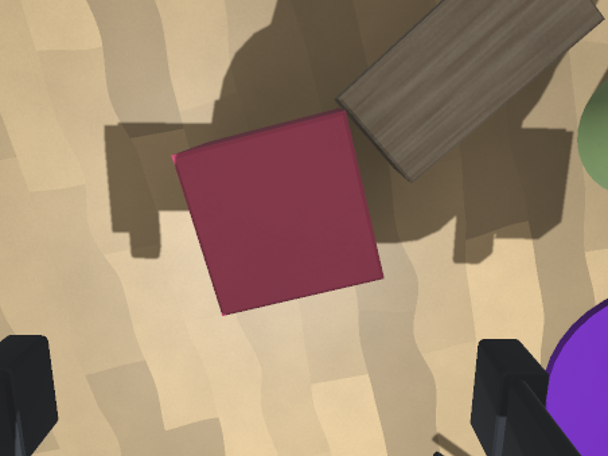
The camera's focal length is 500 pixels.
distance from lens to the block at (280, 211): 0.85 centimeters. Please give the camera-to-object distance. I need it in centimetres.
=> 0.85 centimeters can't be right. It looks like about 13.7 centimeters.
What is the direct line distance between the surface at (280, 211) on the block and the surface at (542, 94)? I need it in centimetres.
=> 10.7 centimeters.
